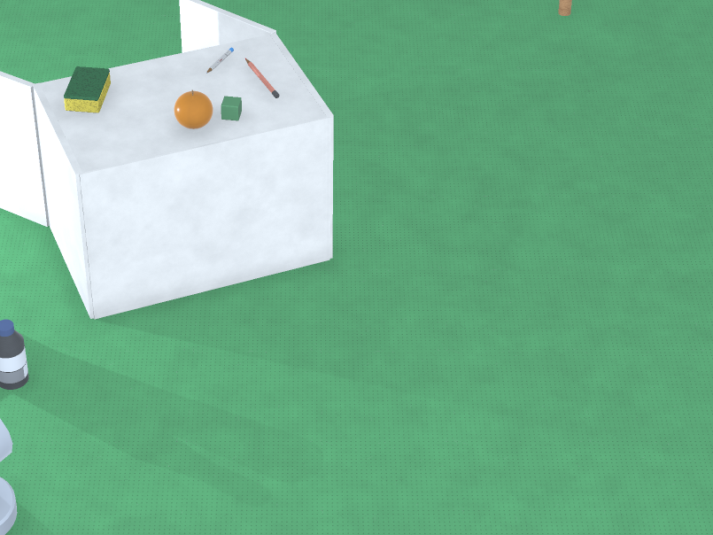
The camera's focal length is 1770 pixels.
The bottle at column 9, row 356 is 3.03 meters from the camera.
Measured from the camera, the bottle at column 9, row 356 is 3.03 meters away.
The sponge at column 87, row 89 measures 0.07 meters across.
